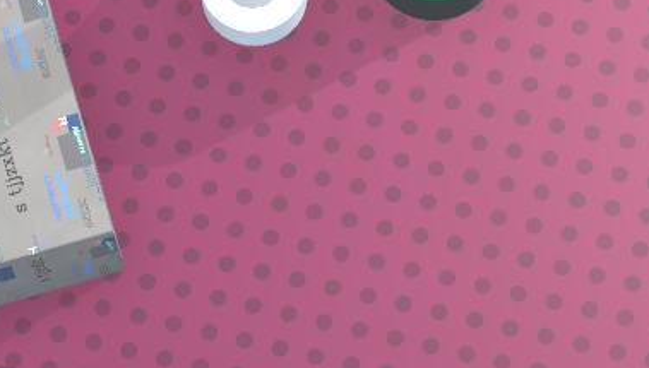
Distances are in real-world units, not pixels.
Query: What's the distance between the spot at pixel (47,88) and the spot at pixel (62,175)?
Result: 0.2 feet
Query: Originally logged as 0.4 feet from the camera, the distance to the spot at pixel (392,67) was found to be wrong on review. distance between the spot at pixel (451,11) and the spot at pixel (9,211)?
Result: 1.1 feet
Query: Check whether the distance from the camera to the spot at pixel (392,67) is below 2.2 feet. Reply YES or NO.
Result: NO
